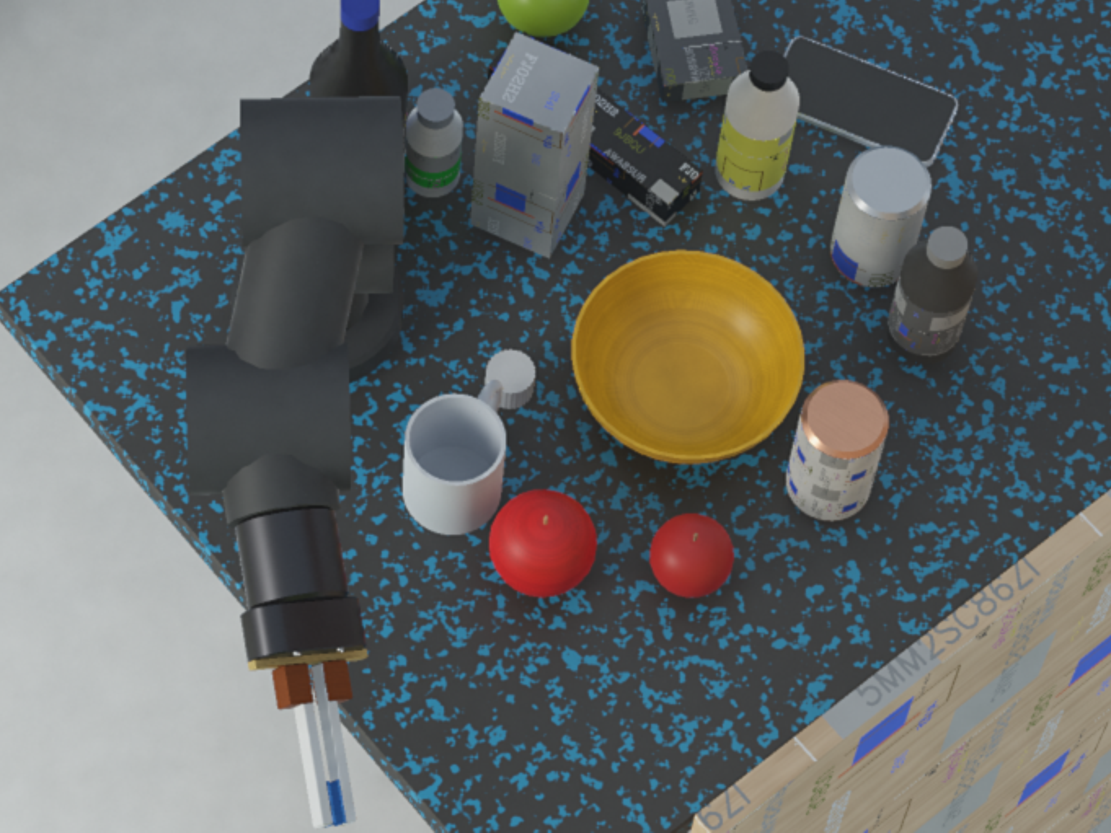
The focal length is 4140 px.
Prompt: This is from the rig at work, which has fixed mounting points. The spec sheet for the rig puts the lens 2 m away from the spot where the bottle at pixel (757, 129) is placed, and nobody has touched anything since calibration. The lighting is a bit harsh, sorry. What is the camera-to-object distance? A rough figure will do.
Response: 2 m

